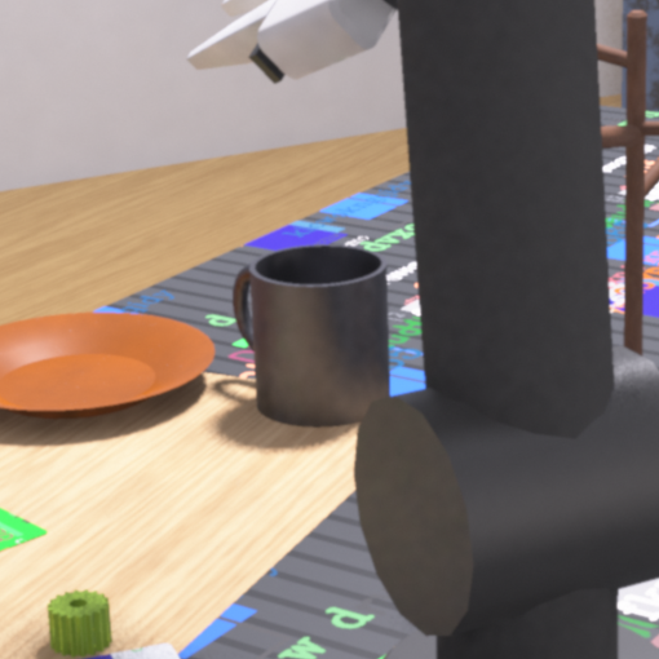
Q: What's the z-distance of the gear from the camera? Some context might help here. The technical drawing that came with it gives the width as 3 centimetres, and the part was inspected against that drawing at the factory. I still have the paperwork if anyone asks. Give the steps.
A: Real span ≈ 3.0 cm, as given
Endpoints: (50, 625), (110, 620)
Span in the image = sqrt((110 - 50)^2 + (625 - 620)^2) = 60 px
Focal length ≈ 2170 px
Depth = focal length * real span / span in the image = 2170 * 3.0 / 60 = 108.5 cm
